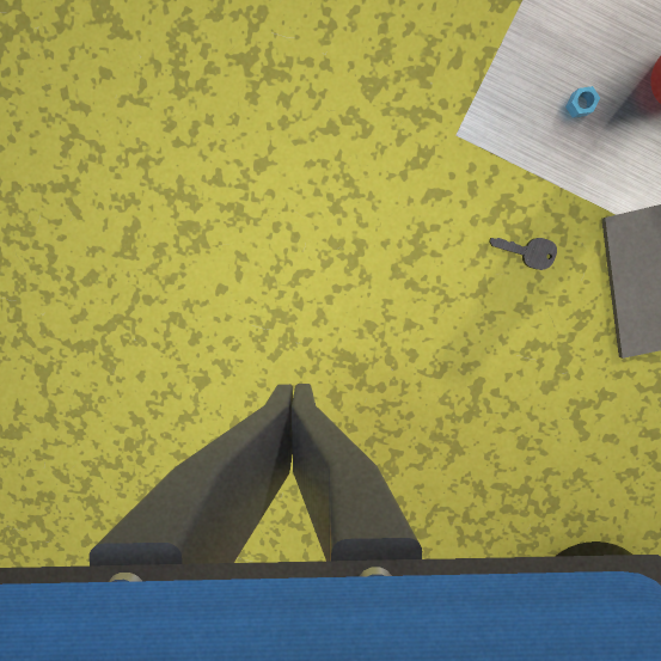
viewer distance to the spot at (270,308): 31.2 cm
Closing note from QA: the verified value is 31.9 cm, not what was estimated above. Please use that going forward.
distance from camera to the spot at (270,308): 31.9 cm
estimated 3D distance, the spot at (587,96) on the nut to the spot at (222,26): 26.4 cm
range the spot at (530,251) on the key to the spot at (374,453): 20.2 cm
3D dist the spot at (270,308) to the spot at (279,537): 20.5 cm
